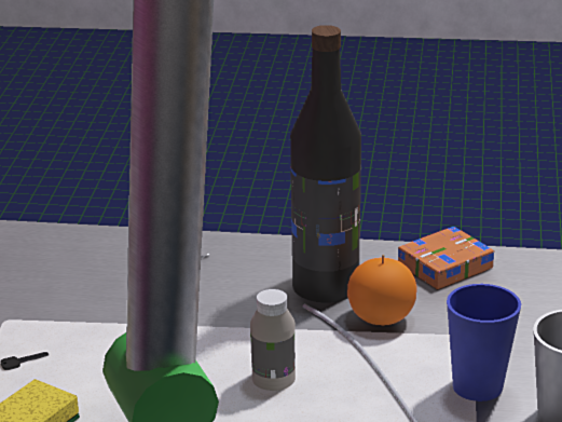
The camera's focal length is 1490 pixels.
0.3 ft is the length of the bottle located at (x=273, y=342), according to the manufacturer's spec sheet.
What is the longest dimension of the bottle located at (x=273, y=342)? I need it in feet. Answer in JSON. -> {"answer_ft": 0.3}
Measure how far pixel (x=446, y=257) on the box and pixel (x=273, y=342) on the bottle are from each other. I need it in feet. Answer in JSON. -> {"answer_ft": 0.9}
